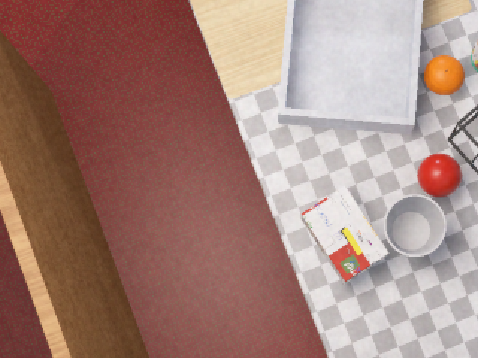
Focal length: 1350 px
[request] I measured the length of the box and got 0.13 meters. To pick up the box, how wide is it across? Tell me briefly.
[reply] 0.08 meters
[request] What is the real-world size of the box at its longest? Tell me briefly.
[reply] You said it's 0.13 meters.
